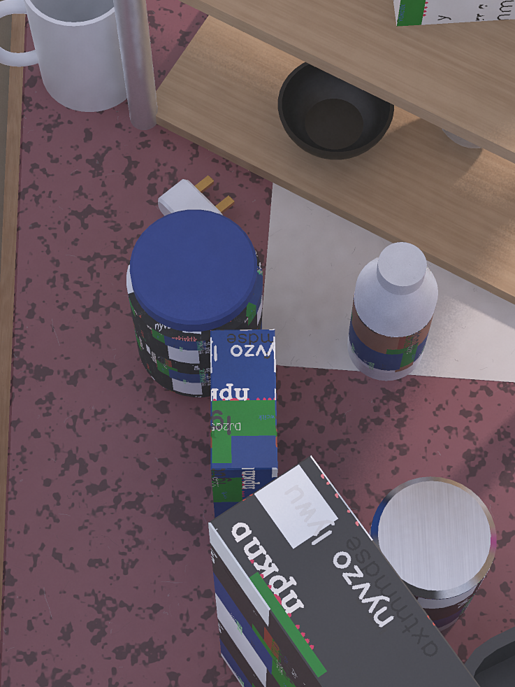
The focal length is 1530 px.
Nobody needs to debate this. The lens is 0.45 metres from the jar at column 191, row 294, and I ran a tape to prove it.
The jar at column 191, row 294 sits 0.45 metres from the camera.
